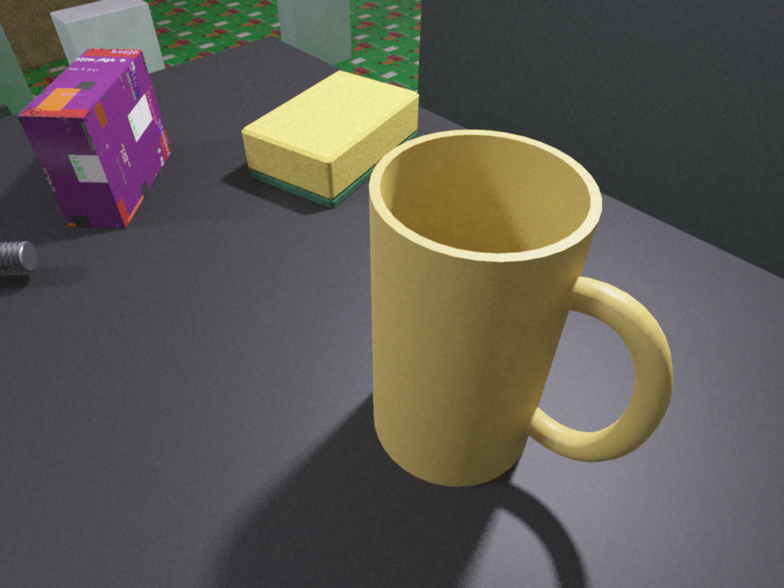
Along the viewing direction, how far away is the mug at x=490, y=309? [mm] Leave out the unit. 153
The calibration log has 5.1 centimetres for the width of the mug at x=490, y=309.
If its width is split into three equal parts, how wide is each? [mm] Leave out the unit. 17
